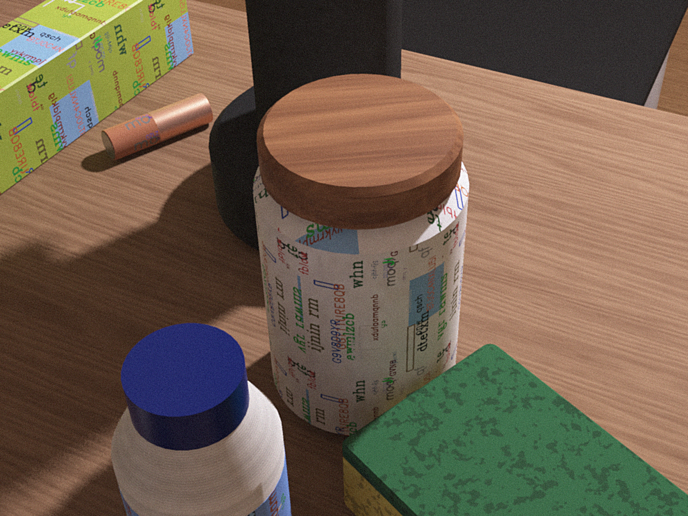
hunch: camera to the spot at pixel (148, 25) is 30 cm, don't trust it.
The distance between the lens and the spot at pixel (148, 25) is 48.8 cm.
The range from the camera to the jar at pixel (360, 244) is 28.2 cm.
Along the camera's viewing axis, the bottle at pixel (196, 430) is 24.2 cm out.
